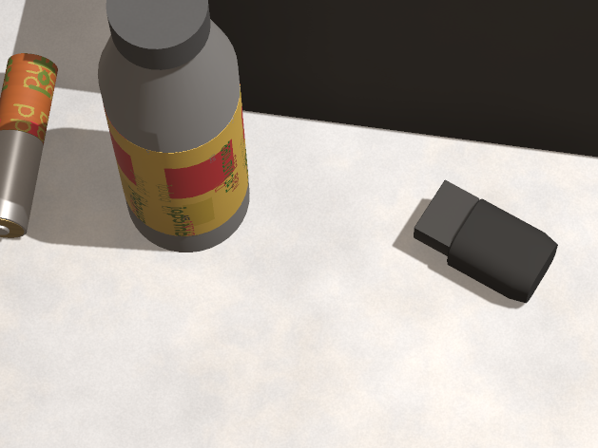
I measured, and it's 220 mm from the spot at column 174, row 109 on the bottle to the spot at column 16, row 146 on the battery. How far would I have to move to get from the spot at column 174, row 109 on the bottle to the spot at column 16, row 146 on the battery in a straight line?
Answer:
220 mm
